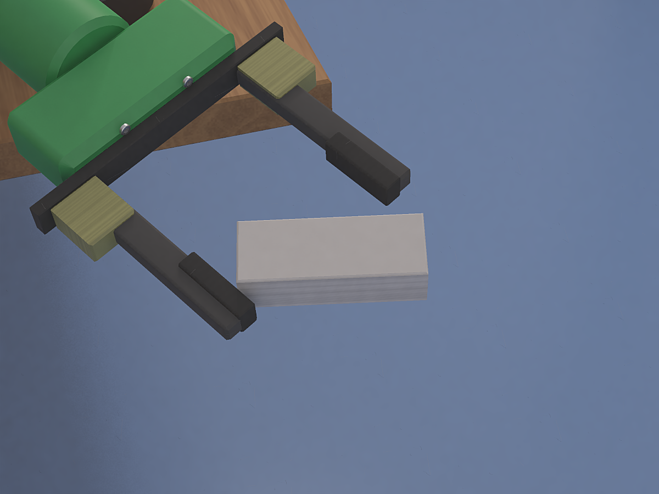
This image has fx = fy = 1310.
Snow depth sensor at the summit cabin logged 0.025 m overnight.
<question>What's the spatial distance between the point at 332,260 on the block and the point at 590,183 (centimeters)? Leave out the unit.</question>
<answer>151.6</answer>
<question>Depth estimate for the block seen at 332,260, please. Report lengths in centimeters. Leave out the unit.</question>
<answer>48.9</answer>
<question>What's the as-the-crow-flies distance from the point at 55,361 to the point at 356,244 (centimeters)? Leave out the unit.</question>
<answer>125.4</answer>
